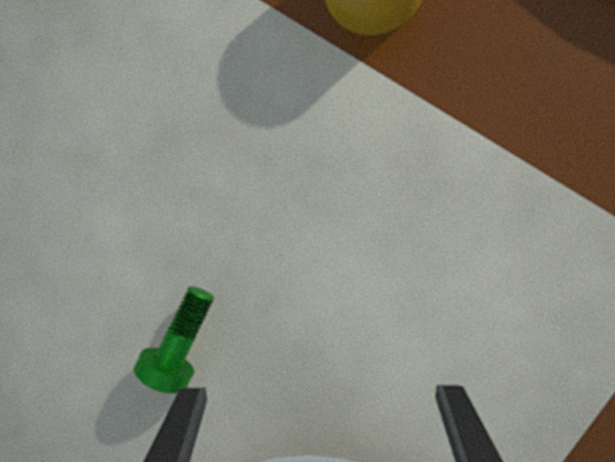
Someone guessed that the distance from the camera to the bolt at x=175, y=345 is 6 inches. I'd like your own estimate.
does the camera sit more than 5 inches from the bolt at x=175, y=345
Yes
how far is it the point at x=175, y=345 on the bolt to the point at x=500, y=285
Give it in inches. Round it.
5 inches
